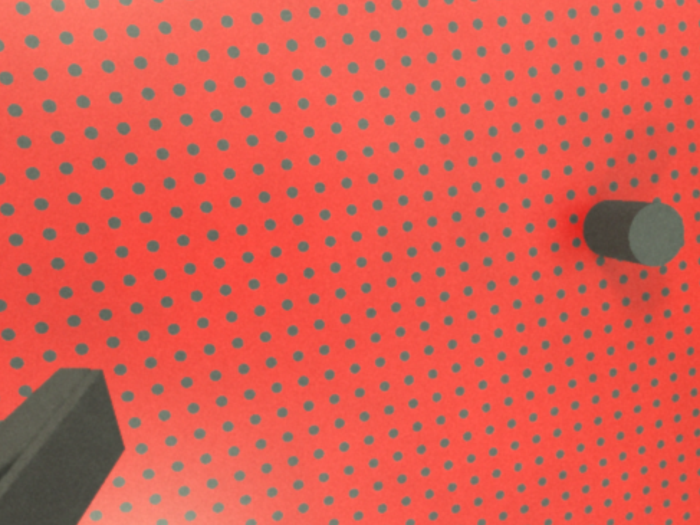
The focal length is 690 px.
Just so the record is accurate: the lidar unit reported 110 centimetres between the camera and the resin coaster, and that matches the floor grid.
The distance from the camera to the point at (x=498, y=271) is 22.6 centimetres.
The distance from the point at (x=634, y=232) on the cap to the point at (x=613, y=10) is 7.7 centimetres.
